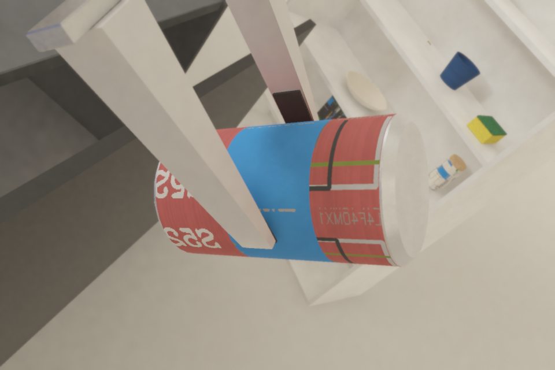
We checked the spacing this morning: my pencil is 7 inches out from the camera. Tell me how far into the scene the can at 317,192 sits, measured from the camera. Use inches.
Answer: 8
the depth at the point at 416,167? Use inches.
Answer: 9
